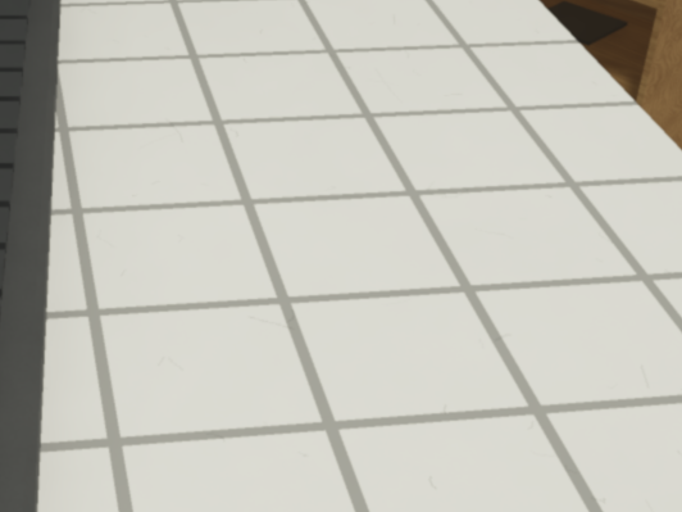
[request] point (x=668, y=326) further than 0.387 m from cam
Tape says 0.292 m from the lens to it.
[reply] No.
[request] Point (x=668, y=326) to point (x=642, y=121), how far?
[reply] 0.095 m.
